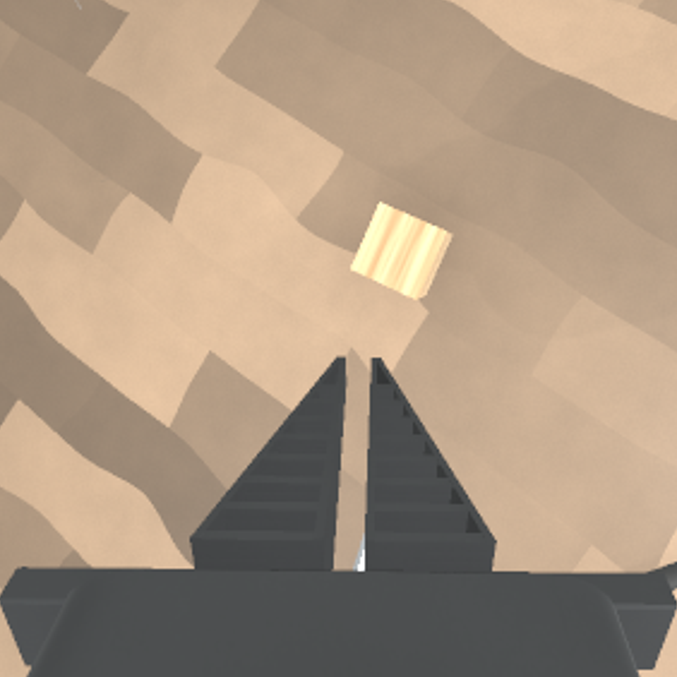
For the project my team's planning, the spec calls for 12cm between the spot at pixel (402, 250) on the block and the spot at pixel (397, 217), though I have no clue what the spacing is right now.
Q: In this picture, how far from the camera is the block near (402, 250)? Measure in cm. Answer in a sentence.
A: The z-distance from the camera to the block near (402, 250) is 17.9cm.
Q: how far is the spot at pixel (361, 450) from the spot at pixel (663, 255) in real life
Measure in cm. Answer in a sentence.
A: In the real scene, the spot at pixel (663, 255) and the spot at pixel (361, 450) are separated by 12.6cm, point to point.
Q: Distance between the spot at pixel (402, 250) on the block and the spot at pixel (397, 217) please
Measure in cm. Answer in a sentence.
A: The straight-line distance between the spot at pixel (402, 250) on the block and the spot at pixel (397, 217) is 1.1cm.
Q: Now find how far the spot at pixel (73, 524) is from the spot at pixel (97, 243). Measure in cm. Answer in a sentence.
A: The distance from the spot at pixel (97, 243) to the spot at pixel (73, 524) is 11.2cm.
